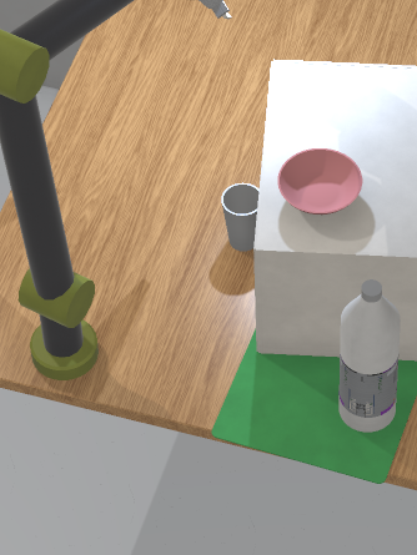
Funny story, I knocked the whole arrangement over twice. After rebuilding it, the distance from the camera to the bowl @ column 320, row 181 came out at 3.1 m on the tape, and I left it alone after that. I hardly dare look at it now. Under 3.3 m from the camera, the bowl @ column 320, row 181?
yes
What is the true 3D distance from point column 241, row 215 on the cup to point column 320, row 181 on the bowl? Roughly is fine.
The segment joining point column 241, row 215 on the cup and point column 320, row 181 on the bowl has a length of 0.2 m.
